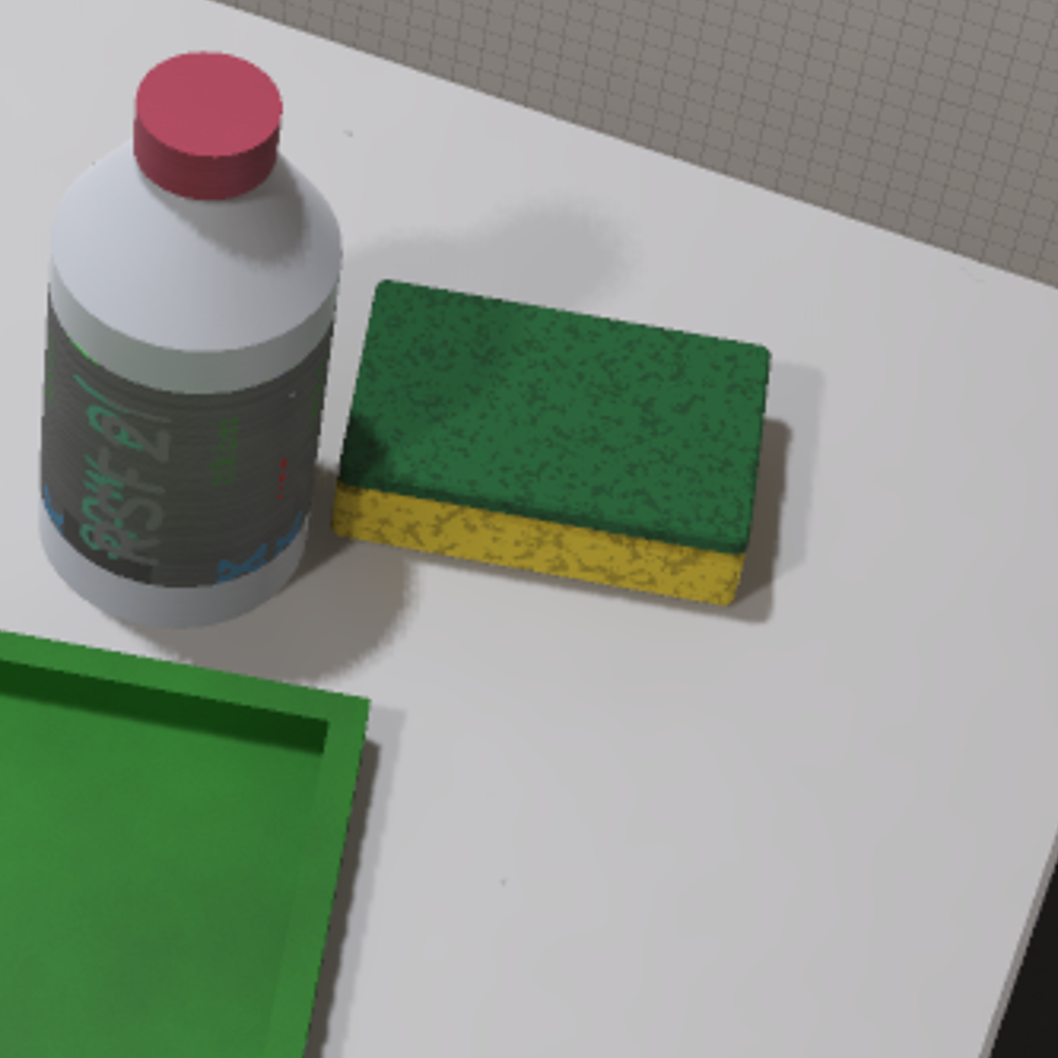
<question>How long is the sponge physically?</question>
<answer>92 mm</answer>
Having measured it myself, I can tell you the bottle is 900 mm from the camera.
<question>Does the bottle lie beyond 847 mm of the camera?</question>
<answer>Yes</answer>
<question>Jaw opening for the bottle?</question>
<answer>64 mm</answer>
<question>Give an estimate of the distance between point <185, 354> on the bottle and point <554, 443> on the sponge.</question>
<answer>127 mm</answer>
